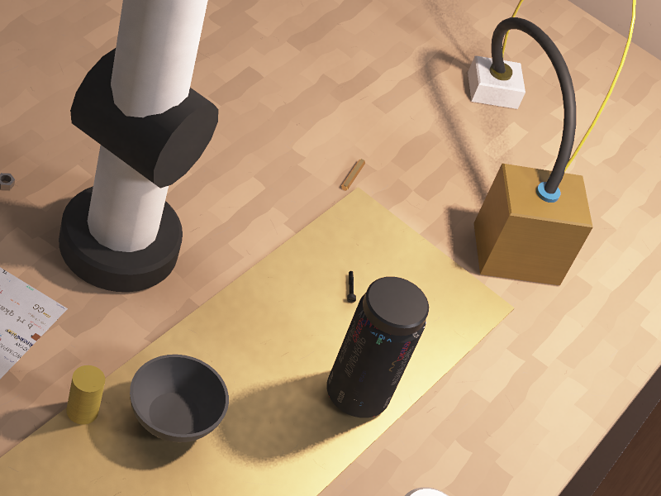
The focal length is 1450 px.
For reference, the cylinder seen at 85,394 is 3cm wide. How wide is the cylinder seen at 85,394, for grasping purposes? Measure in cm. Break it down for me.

Actual span = 3.0 cm (your figure)
No estimate is needed, so the answer is 3.0 cm.
